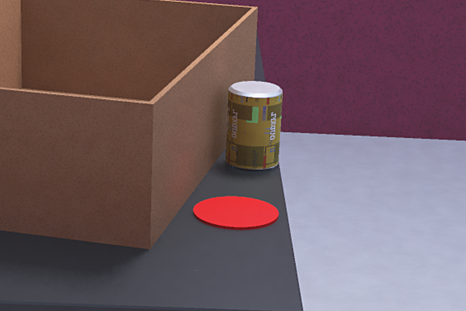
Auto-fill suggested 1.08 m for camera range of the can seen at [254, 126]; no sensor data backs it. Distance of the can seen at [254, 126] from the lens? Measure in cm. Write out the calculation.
Physical size: about 12.3 cm
Edges: (251, 171), (255, 81)
Apparent size = sqrt((255 - 251)^2 + (171 - 81)^2) = 90 px
Focal length: about 1160 px
Distance = focal length * physical size / apparent size = 1160 * 12.3 / 90 = 158.5 cm
